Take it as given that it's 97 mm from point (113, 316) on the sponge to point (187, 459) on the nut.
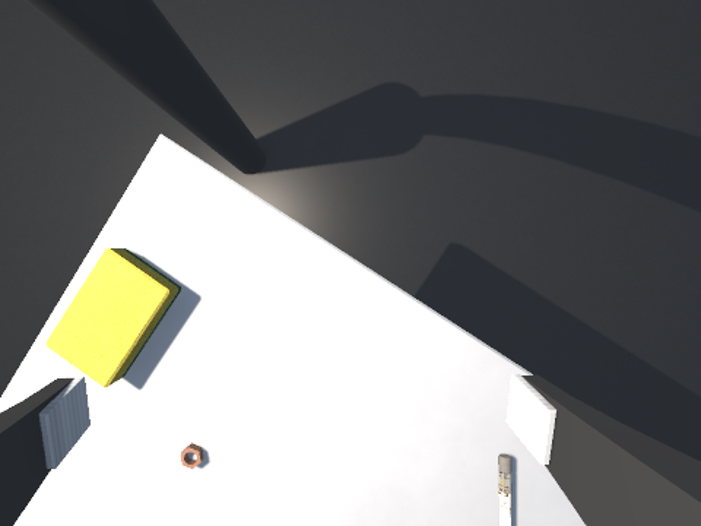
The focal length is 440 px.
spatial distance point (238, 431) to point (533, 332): 777 mm.
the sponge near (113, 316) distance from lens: 233 mm.
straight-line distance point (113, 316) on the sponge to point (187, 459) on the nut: 97 mm.
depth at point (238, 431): 259 mm.
